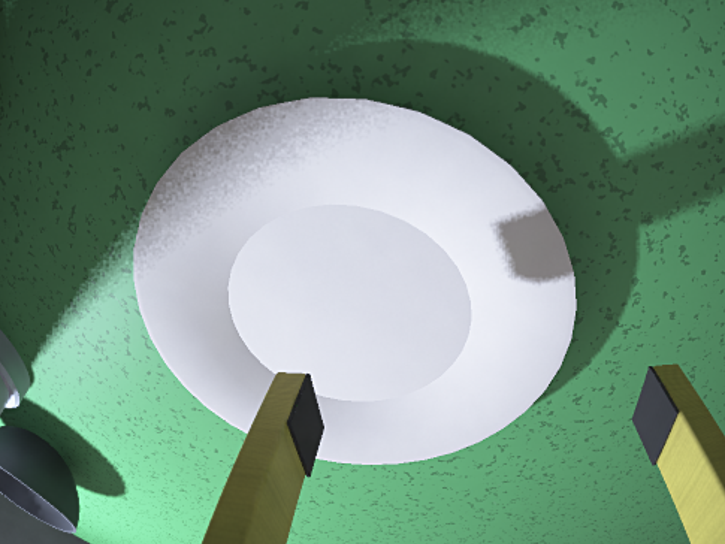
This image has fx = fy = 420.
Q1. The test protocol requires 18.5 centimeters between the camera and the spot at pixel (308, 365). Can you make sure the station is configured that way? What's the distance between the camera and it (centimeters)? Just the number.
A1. 19.5

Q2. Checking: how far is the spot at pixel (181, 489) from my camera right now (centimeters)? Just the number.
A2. 30.7

